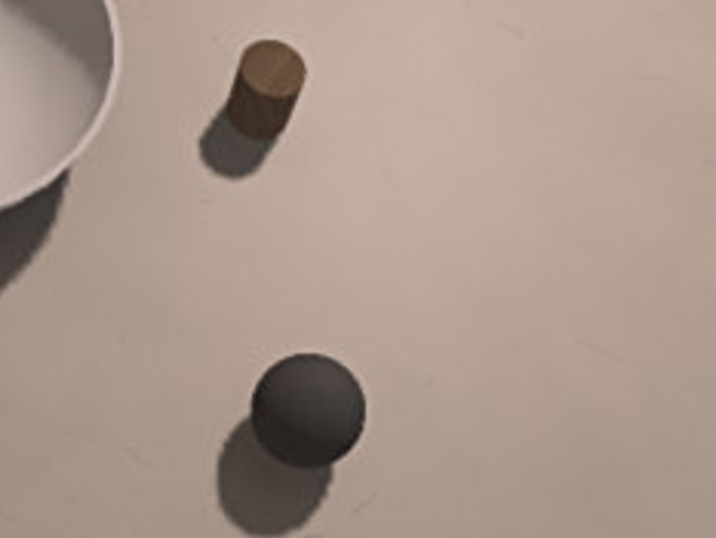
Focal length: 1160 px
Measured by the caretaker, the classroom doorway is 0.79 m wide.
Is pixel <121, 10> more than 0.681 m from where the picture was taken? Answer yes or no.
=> No
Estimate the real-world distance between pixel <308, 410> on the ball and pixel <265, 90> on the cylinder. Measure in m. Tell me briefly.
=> The distance is about 0.14 m.
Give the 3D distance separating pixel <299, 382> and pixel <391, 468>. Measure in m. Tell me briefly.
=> Around 0.064 m, point to point.
